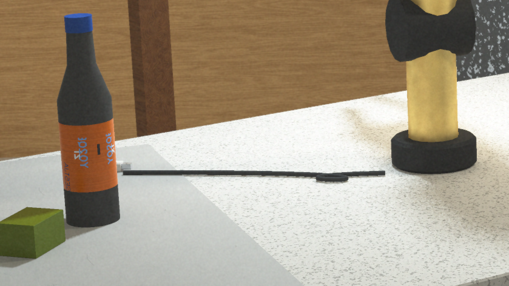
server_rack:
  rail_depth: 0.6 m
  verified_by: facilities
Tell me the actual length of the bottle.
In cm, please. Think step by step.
Distance from the camera ≈ 169.6 cm
Endpoints: (77, 13), (93, 226)
Apparent size = √((93 - 77)² + (226 - 13)²) = 214 px
Focal length ≈ 1560 px
True size = distance from the camera · apparent size / focal length = 169.6 · 214 / 1560 = 23.3 cm
